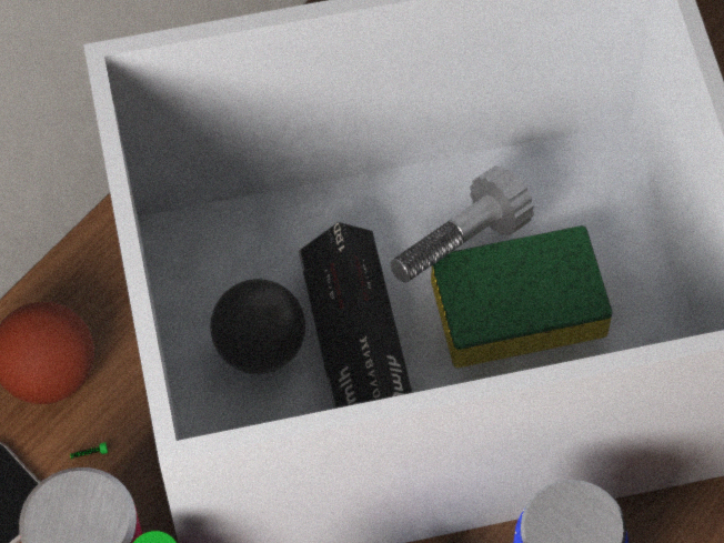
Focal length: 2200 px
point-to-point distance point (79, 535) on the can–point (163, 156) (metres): 0.3
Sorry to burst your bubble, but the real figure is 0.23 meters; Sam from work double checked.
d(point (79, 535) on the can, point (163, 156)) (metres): 0.23
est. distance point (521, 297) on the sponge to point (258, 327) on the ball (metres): 0.15
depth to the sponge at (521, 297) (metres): 1.2
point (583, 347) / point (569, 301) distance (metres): 0.03
